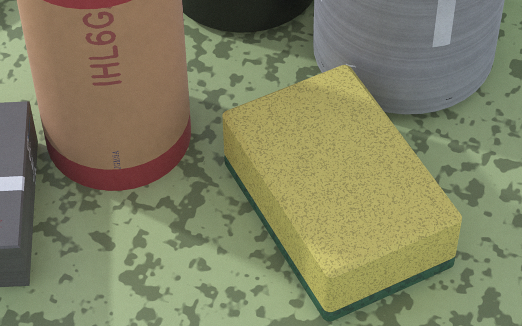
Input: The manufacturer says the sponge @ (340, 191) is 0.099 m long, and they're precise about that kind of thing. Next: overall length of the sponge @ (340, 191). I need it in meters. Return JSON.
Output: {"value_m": 0.099}
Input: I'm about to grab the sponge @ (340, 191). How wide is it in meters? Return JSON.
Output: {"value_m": 0.069}
